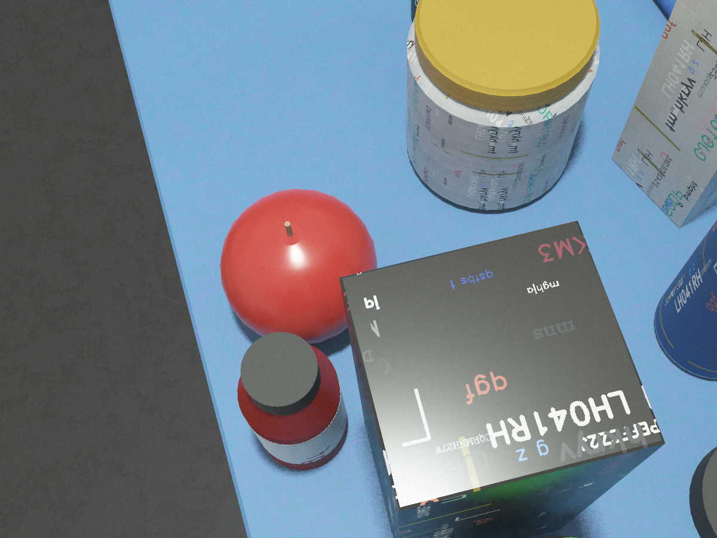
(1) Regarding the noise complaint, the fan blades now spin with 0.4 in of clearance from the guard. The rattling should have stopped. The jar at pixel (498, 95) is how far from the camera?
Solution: 14.3 in
